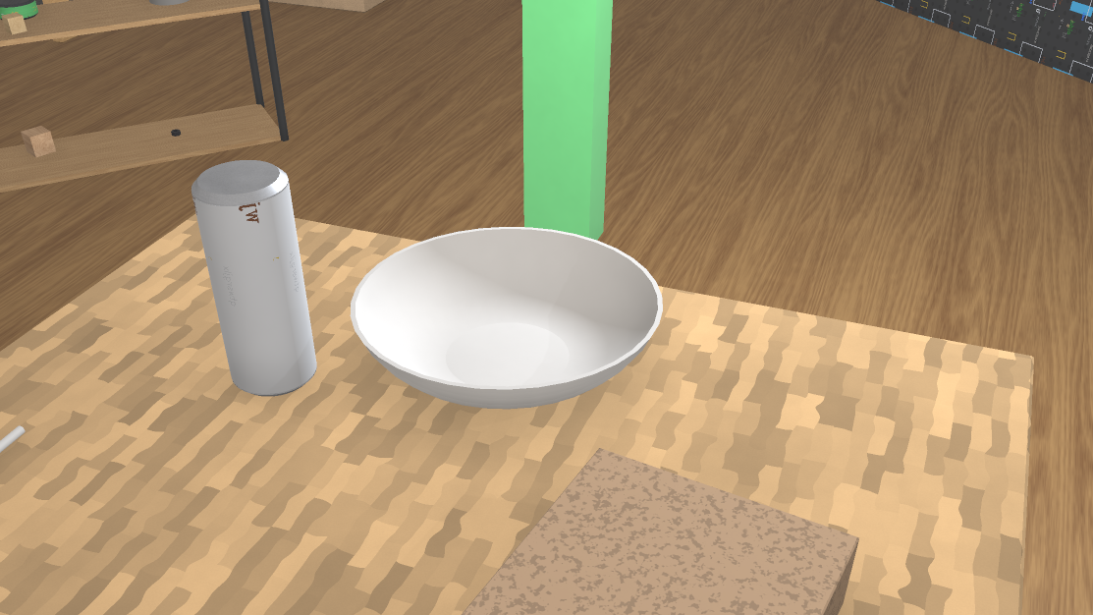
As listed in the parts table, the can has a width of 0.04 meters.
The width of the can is 0.04 meters.
